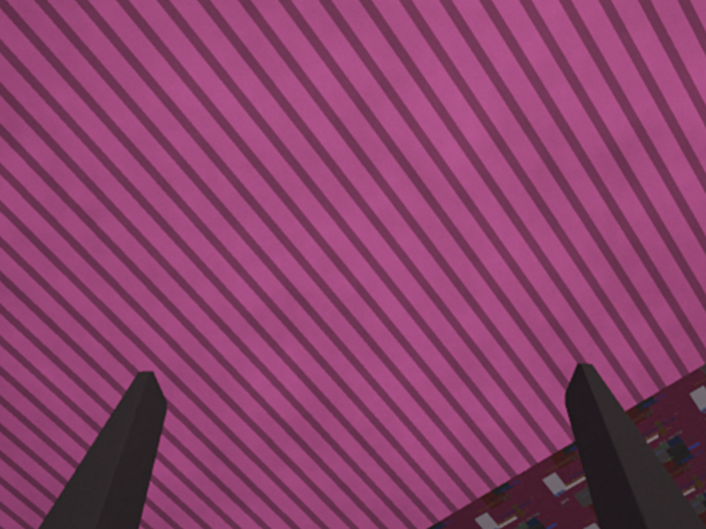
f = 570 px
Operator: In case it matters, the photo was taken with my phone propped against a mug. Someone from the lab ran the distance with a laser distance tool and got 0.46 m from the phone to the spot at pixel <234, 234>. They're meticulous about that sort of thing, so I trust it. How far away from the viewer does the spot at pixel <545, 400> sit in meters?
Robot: 0.516 m
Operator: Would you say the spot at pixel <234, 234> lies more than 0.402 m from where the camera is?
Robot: yes
